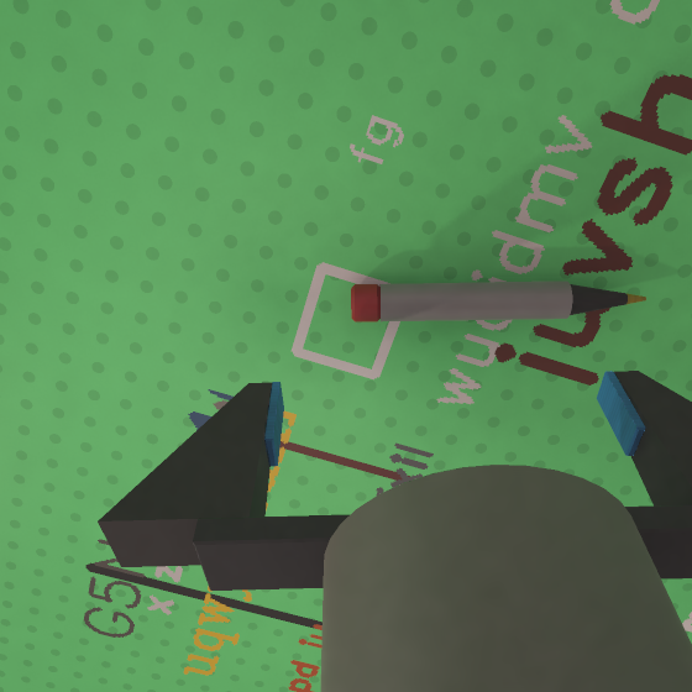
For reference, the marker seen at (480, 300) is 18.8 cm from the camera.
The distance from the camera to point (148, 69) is 17.5 cm.
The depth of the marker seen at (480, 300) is 18.8 cm.
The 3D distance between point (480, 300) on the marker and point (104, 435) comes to 15.7 cm.
